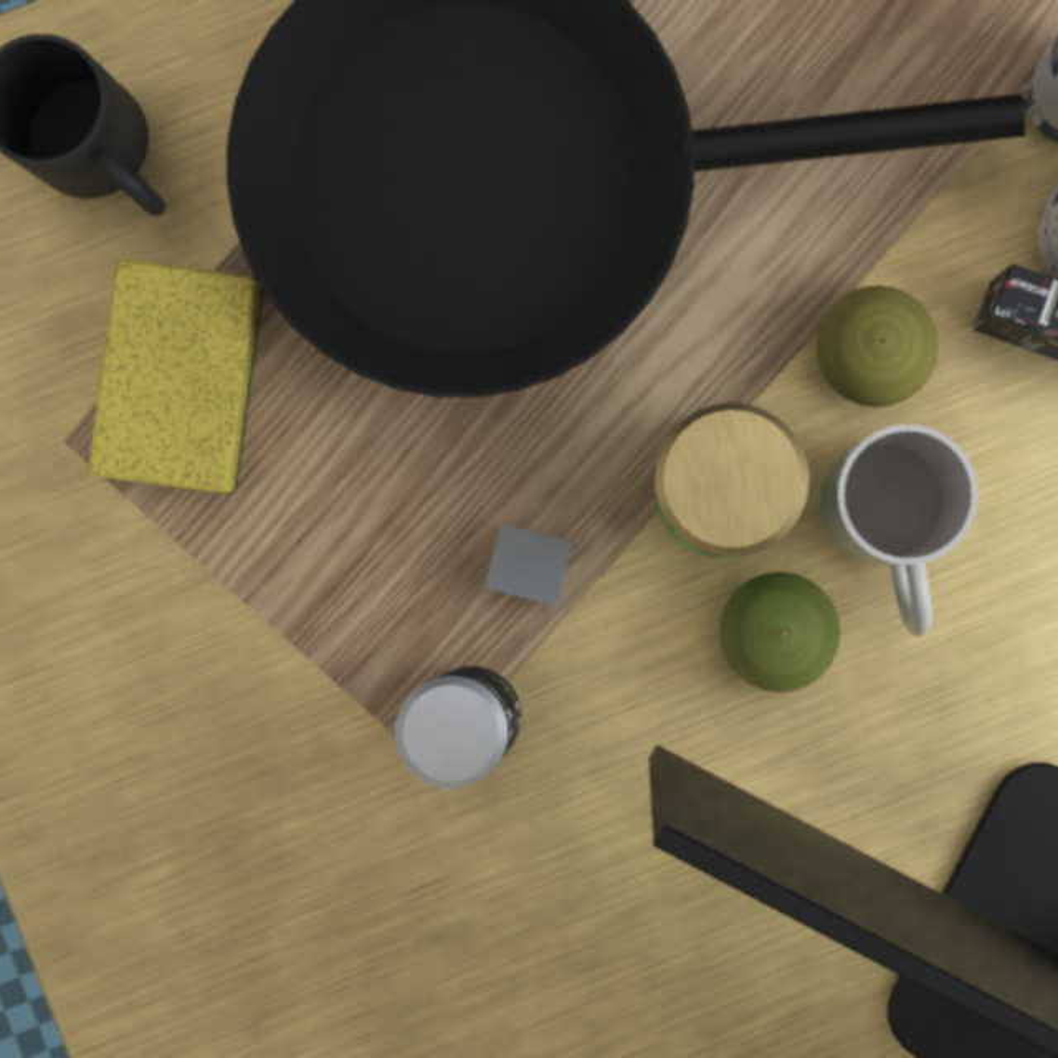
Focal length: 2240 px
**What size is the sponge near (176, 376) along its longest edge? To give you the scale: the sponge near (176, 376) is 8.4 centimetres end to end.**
The span of the sponge near (176, 376) along its longest direction is 8.4 centimetres.

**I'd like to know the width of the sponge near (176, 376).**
The width across the sponge near (176, 376) works out to 5.7 centimetres.

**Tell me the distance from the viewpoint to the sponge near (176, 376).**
The camera sees the sponge near (176, 376) at a depth of 86 centimetres.

